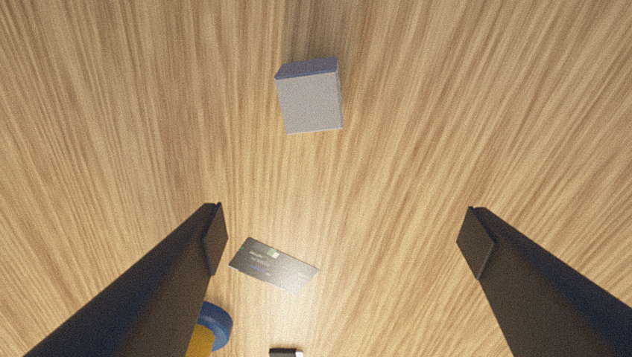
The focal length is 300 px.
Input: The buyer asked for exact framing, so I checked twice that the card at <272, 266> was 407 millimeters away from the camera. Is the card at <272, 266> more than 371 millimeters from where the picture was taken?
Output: Yes
